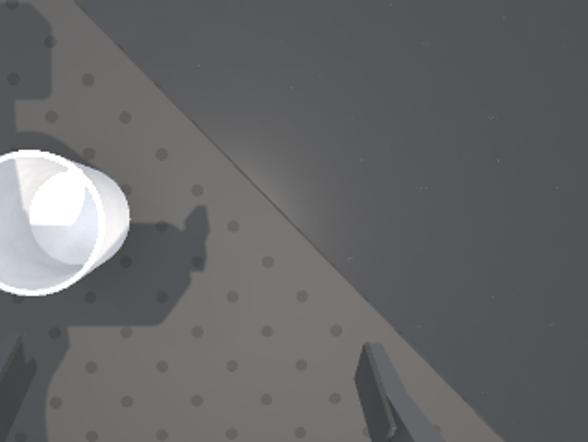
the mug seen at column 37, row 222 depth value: 29.5 centimeters
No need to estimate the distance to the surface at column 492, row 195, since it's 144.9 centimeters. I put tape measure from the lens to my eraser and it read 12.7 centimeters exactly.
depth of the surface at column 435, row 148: 140 centimeters
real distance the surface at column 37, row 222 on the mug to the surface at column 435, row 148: 126.2 centimeters
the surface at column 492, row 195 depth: 144.9 centimeters
